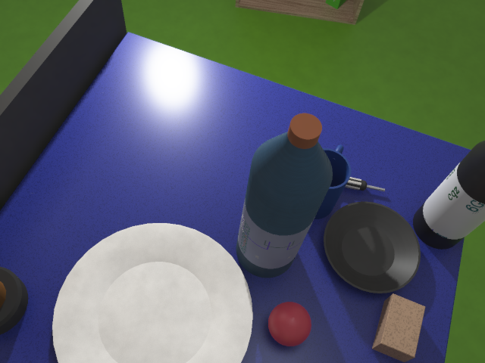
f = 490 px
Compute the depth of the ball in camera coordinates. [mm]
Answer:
Approx. 618 millimetres.
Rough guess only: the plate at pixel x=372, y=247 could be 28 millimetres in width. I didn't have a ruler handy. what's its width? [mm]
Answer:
Approx. 143 millimetres.
